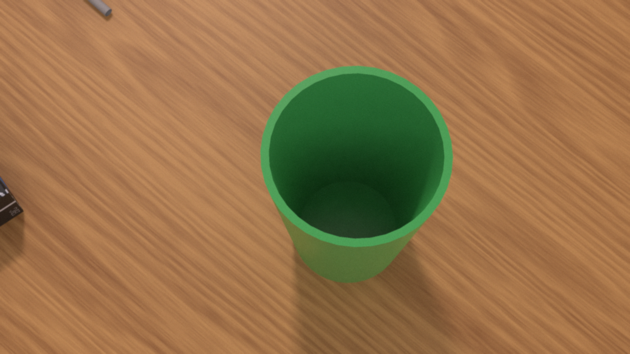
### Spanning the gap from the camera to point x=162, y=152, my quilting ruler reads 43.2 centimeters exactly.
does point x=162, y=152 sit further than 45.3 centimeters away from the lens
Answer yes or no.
No.

